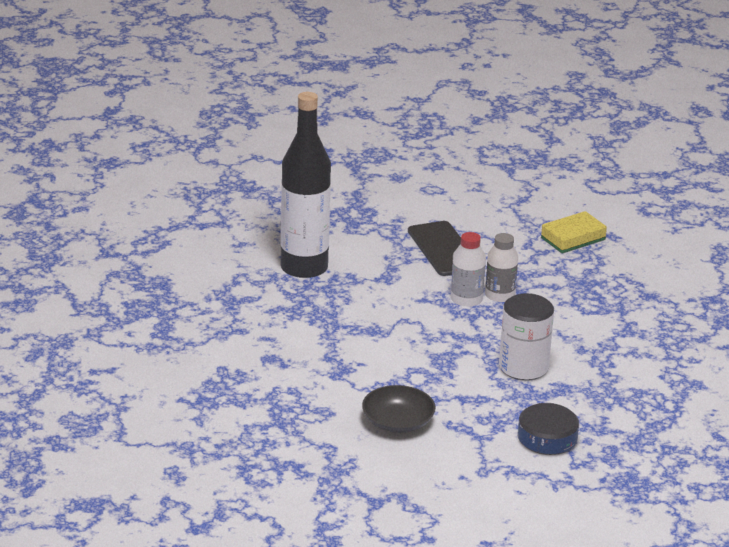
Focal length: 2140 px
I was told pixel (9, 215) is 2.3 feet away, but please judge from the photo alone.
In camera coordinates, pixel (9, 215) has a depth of 11.5 feet.
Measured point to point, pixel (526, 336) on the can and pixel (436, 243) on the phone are 1.3 feet apart.
